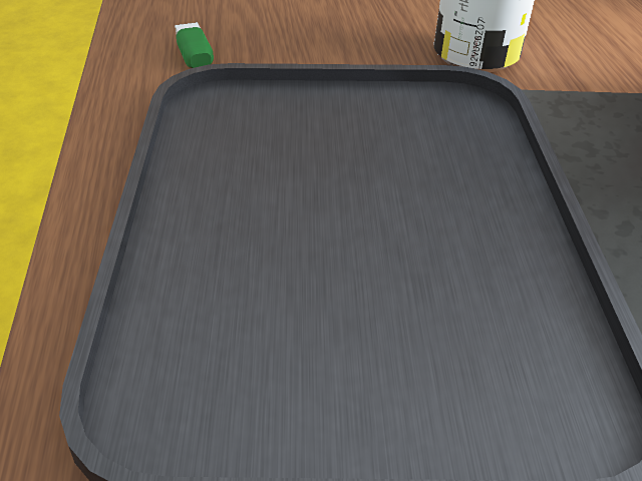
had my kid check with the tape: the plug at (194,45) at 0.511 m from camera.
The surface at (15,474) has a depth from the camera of 0.269 m.
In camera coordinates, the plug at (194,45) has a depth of 0.511 m.
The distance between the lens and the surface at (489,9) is 0.487 m.
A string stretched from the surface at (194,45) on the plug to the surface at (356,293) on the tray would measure 0.262 m.
